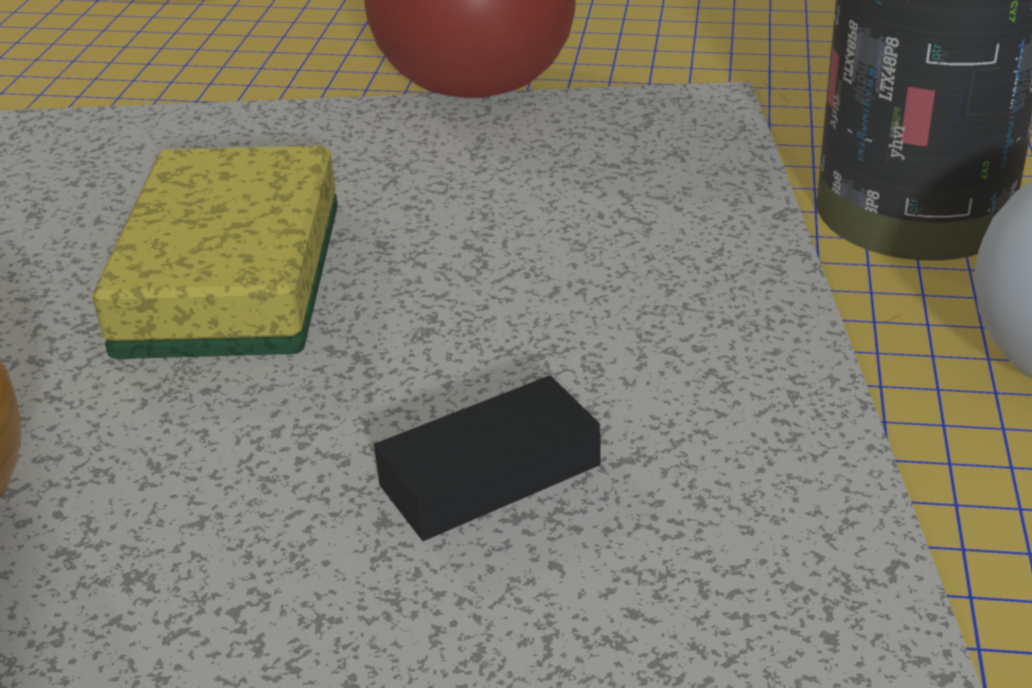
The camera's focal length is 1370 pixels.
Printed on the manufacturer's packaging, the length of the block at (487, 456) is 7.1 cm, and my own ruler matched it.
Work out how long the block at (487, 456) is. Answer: 7.1 cm
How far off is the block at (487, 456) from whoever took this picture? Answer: roughly 43.9 cm
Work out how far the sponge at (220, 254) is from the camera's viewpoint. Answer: roughly 51.5 cm
